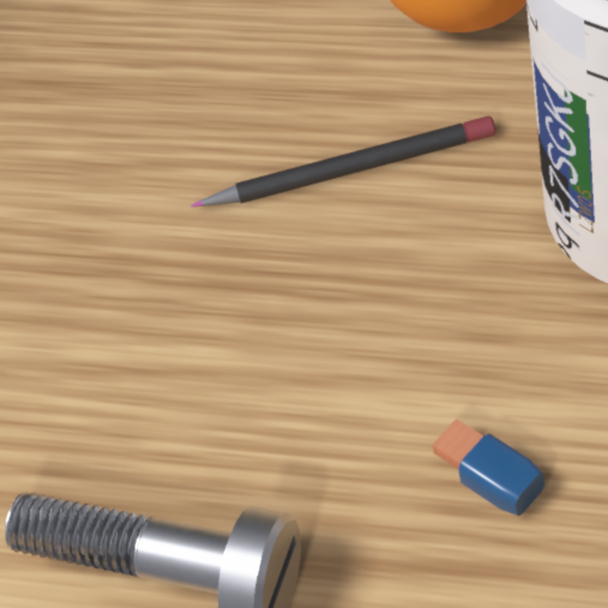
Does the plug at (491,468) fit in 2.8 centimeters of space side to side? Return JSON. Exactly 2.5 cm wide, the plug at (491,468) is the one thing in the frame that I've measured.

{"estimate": true}

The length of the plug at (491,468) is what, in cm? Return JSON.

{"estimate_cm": 5.1}

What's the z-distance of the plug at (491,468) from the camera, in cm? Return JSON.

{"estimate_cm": 80.3}

